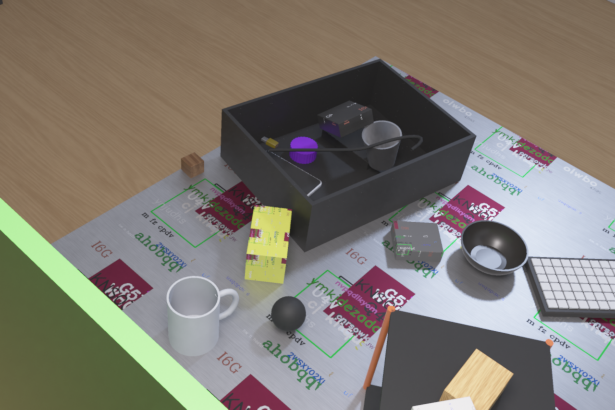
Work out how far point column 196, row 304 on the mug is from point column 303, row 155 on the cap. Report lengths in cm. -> 43.1 centimeters.
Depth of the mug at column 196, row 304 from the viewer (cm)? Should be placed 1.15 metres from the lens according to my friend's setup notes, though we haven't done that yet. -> 110.9 centimeters.
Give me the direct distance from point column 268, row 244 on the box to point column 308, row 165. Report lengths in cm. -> 30.1 centimeters.
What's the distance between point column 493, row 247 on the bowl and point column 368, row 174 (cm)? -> 29 centimeters.
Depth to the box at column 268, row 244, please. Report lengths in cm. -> 116.8 centimeters.
